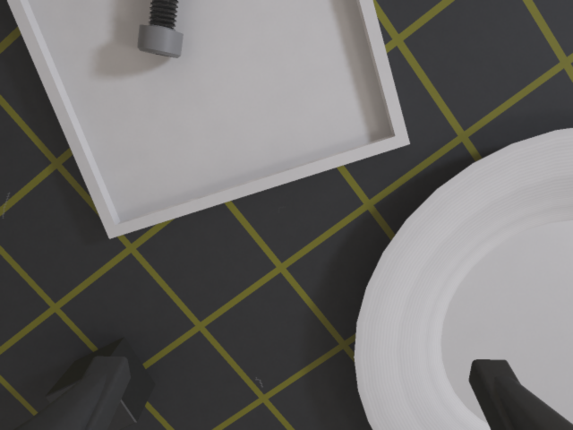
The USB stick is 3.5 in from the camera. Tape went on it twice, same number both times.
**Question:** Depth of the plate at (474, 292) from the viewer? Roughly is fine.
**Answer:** 9 in

